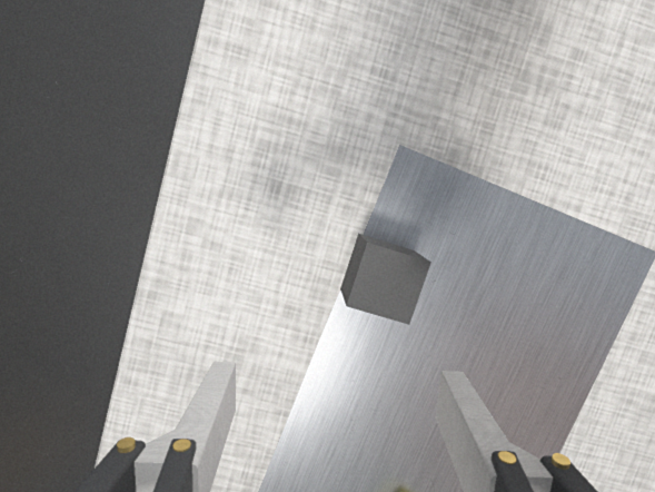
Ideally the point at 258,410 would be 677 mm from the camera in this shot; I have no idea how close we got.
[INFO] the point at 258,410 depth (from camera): 324 mm
